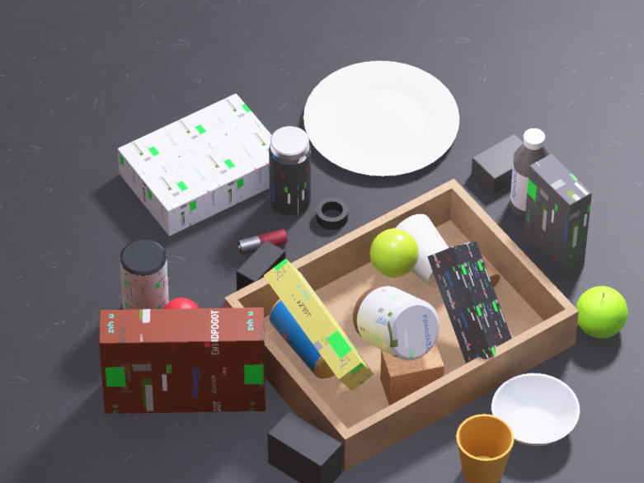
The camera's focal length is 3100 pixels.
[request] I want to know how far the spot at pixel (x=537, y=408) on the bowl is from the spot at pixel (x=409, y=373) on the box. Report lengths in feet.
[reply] 0.6 feet
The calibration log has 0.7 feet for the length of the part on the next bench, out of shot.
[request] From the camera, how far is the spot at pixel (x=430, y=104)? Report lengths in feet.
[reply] 15.4 feet
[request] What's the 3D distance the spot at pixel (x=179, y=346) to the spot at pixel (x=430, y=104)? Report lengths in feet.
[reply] 2.3 feet
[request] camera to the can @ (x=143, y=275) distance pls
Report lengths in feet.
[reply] 14.3 feet
